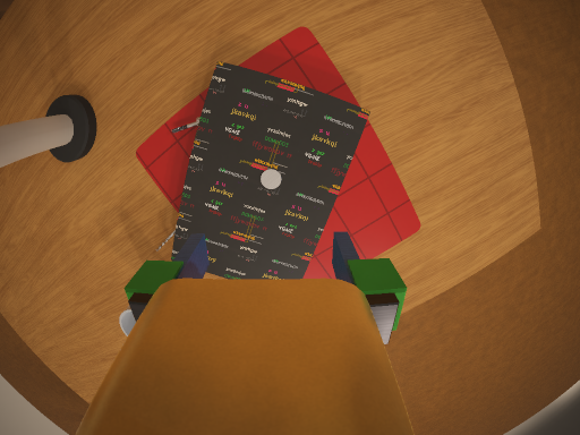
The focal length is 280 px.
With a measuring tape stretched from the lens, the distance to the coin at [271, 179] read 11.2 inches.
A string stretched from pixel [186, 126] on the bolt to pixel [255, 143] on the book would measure 3.4 inches.
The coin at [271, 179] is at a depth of 11.2 inches.
